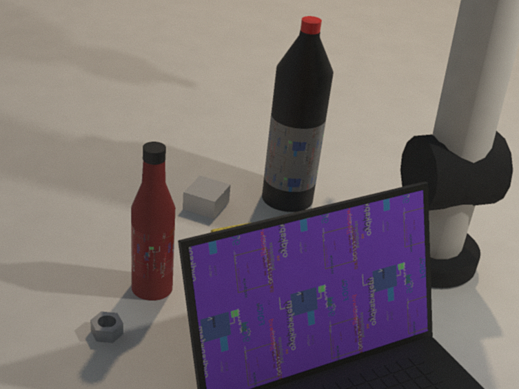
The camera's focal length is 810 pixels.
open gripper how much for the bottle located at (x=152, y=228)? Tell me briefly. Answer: The width of the bottle located at (x=152, y=228) is 5.8 cm.
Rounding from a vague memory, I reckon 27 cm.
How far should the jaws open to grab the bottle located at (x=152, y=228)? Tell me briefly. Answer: The width of the bottle located at (x=152, y=228) is 5.8 cm.
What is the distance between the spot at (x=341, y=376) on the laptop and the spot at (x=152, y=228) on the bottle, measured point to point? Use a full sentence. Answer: The vector from the spot at (x=341, y=376) on the laptop to the spot at (x=152, y=228) on the bottle has a length of 31.2 cm.
